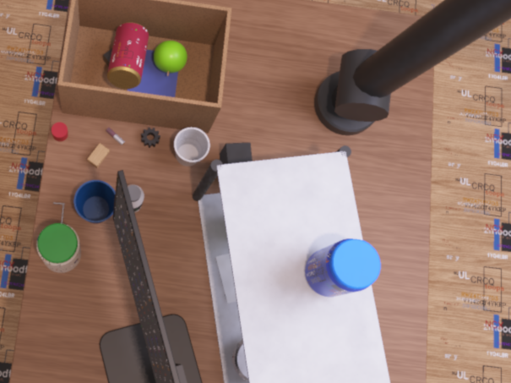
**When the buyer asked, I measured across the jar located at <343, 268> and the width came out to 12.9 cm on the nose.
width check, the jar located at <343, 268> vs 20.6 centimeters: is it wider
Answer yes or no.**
no

